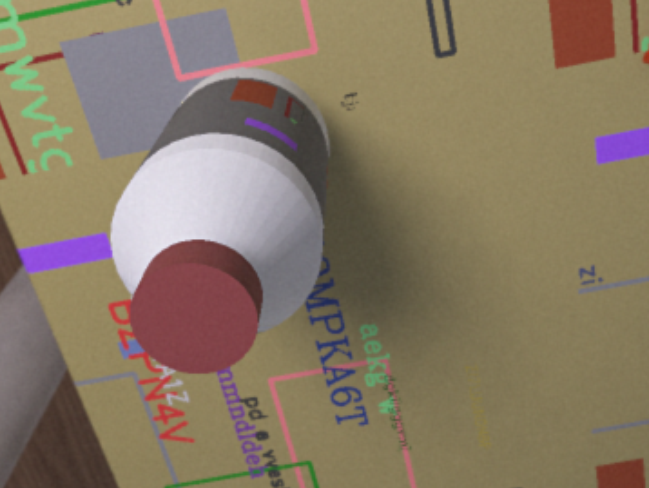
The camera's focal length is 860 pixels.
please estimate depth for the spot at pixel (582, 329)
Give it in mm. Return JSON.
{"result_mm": 352}
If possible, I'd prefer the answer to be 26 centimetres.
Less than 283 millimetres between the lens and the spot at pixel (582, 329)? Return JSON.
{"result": false}
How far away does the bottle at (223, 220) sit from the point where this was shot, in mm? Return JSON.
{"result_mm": 216}
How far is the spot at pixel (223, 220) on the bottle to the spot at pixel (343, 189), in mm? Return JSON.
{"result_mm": 118}
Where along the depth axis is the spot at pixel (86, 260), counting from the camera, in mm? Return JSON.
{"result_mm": 345}
